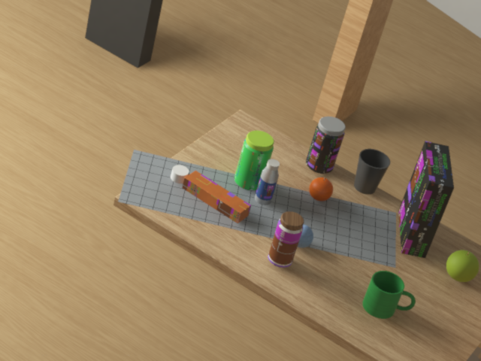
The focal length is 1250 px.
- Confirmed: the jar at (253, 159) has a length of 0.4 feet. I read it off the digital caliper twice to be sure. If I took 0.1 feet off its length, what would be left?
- 0.3 feet
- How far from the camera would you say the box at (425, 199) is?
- approx. 7.8 feet
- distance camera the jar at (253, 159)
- approx. 8.1 feet
